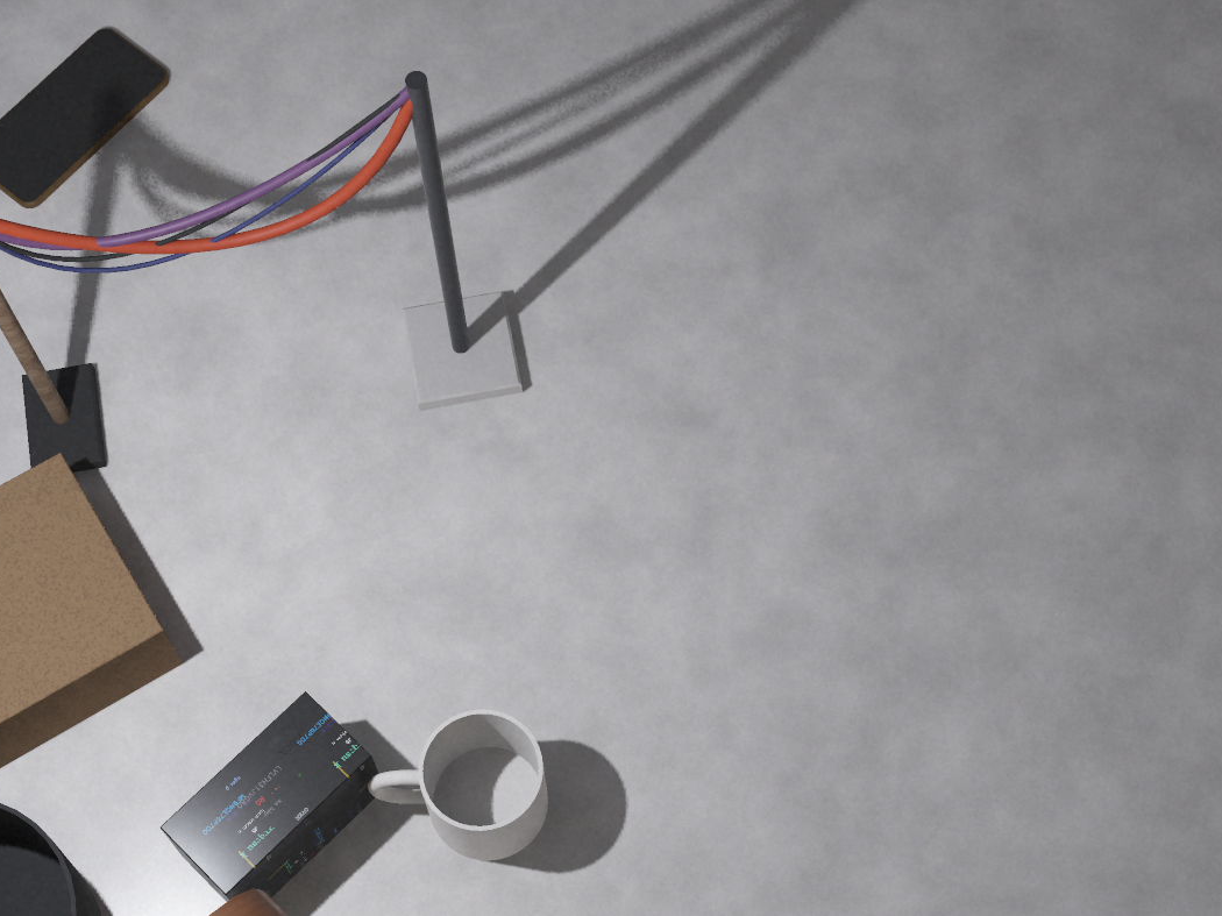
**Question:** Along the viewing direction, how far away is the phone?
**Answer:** roughly 1.76 m

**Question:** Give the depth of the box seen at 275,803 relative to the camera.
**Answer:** roughly 1.47 m

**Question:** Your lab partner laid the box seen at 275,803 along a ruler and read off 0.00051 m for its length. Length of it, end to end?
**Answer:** That 0.00051 m doesn't fit this picture. I'd estimate 0.13 m.

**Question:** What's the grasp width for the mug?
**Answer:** roughly 0.09 m

